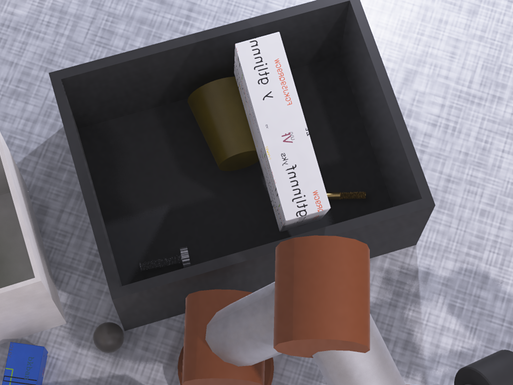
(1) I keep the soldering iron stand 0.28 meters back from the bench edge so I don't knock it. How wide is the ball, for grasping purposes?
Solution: 0.04 meters
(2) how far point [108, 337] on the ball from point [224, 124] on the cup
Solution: 0.31 meters
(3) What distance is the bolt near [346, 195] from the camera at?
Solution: 1.67 meters
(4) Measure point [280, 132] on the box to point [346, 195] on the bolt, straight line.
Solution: 0.23 meters
